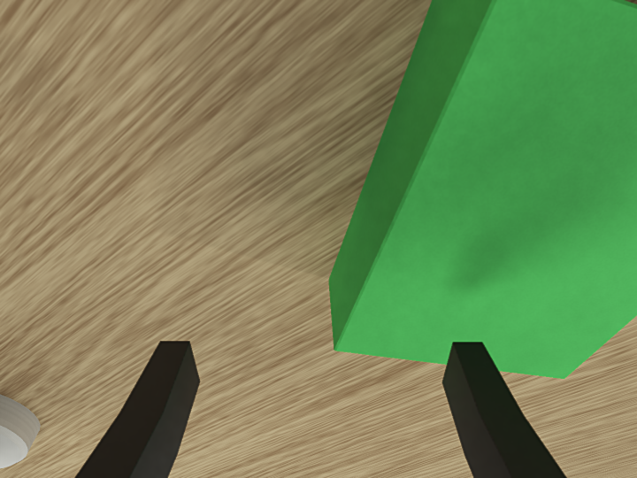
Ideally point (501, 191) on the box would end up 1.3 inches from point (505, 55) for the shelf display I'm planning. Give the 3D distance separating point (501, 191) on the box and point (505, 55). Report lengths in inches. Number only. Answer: 1.6
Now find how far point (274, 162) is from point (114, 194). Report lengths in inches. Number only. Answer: 2.8
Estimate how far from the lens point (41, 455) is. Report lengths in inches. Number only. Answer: 12.8
